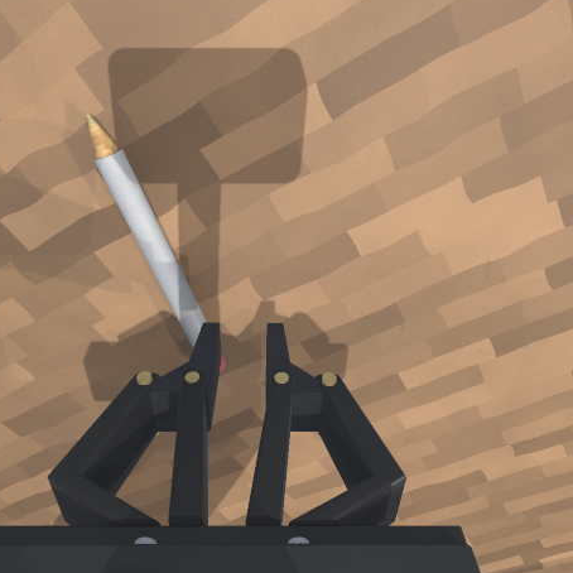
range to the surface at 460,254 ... 188 mm.
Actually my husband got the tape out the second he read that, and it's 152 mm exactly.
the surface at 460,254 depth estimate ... 152 mm.
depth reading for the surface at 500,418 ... 198 mm.
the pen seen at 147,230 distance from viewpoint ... 135 mm.
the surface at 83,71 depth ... 118 mm.
